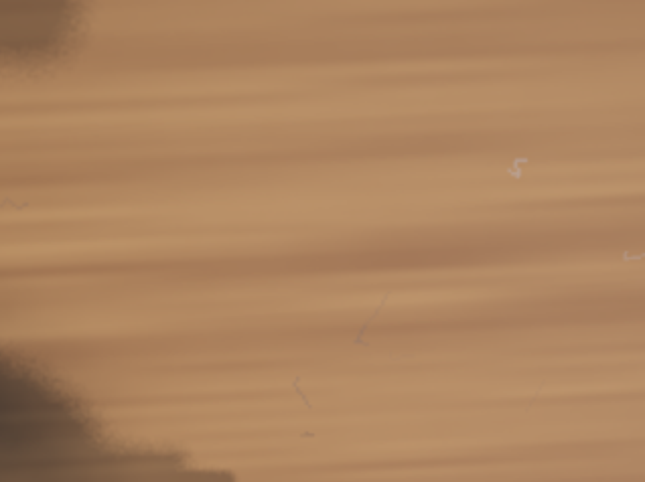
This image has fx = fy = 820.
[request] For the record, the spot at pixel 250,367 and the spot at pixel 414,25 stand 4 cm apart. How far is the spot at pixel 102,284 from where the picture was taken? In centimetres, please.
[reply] 9
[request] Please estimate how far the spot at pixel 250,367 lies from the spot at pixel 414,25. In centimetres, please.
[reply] 4
